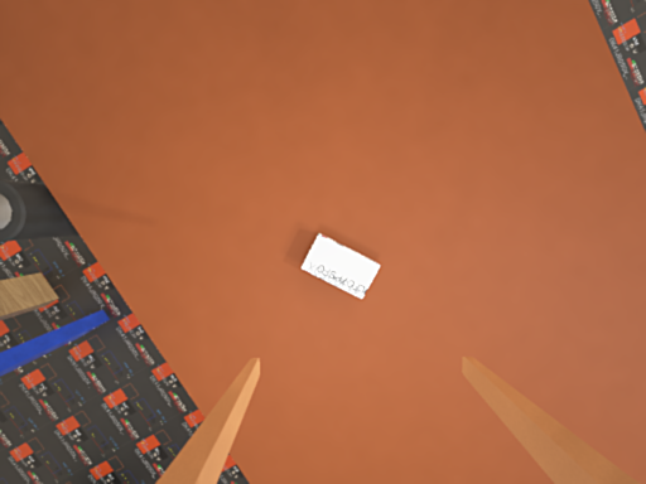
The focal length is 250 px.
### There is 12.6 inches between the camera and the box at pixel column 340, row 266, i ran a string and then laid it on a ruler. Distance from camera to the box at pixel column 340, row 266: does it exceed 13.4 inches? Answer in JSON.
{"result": false}

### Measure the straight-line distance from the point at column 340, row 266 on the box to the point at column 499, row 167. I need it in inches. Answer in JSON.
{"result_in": 10}

